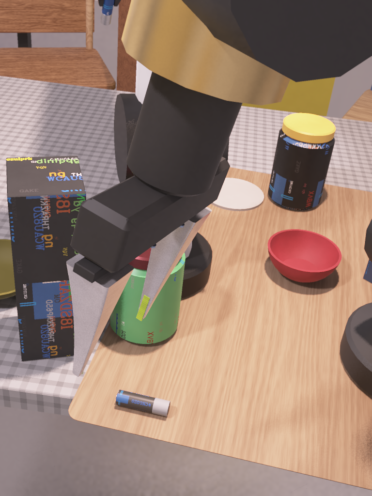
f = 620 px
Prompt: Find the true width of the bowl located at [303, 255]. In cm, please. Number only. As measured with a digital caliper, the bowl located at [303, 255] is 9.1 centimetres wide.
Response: 9.1

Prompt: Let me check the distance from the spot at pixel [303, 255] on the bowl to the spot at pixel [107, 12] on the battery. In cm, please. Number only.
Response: 57.5

